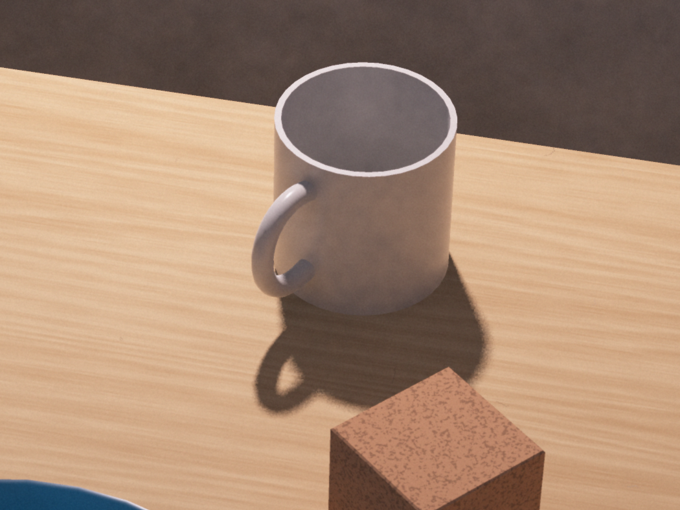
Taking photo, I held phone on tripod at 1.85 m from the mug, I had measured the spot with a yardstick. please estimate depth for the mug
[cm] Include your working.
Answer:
Distance from the camera ≈ 185.0 cm, as given
There's nothing to calculate: the depth is 185.0 cm.
